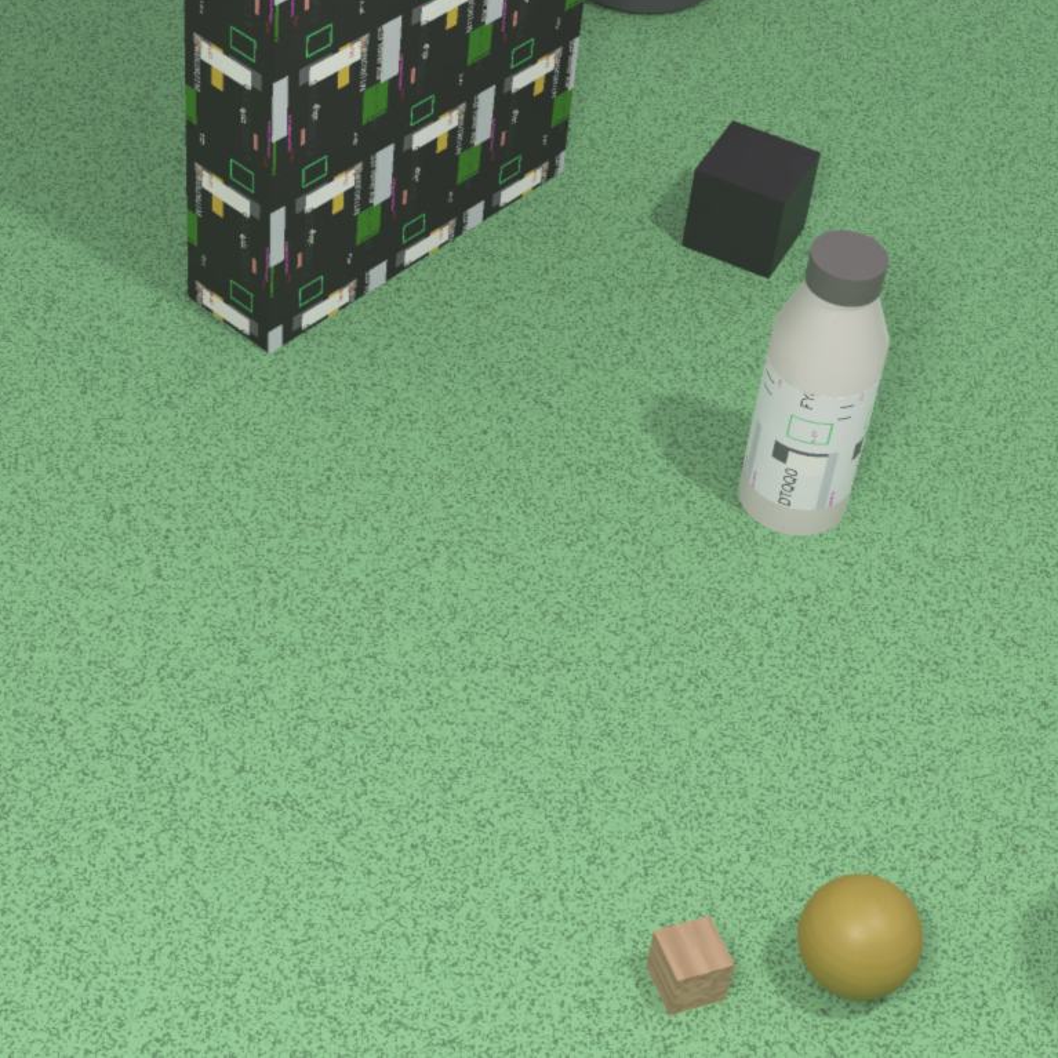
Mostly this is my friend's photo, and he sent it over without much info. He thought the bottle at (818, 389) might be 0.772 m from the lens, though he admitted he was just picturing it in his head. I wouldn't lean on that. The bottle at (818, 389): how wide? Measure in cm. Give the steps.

Distance ≈ 93.9 cm
Opposite edges: (763, 368), (874, 396)
Span in pixels = √((874 - 763)² + (396 - 368)²) = 114 px
Focal length ≈ 2410 px
True span = distance · span in pixels / focal length = 93.9 · 114 / 2410 = 4.4 cm
